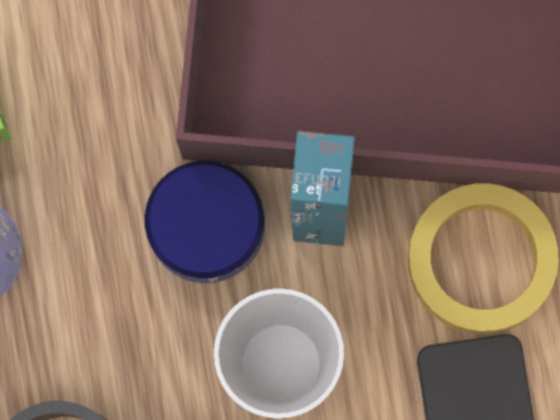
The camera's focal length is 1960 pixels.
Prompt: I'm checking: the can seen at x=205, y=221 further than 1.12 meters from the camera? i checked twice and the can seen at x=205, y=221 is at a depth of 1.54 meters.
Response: yep

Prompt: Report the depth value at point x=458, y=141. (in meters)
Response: around 1.58 meters

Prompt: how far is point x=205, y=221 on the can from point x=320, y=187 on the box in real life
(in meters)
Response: around 0.18 meters

